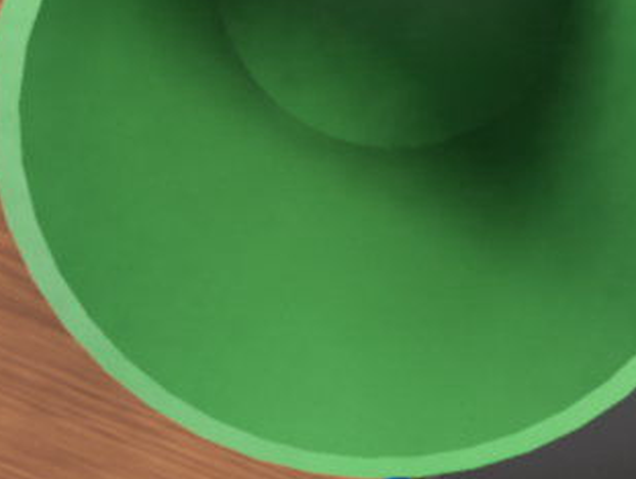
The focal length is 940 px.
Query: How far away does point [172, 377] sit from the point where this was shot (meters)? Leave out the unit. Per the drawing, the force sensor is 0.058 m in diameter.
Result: 0.11
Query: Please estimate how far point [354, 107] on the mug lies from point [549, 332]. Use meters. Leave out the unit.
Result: 0.09
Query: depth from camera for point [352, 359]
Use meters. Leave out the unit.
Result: 0.128
